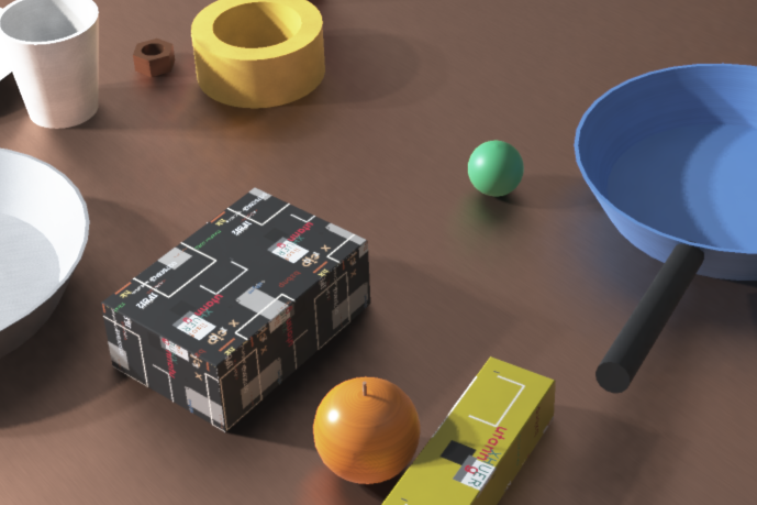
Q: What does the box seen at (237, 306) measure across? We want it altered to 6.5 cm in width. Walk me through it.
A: Depth ≈ 104.5 cm
Opposite edges: (185, 240), (297, 367)
Size in pixels = √((297 − 185)² + (367 − 240)²) = 169 px
Focal length ≈ 1540 px
Actual size = depth × size in pixels ÷ focal length = 104.5 × 169 ÷ 1540 = 11.5 cm
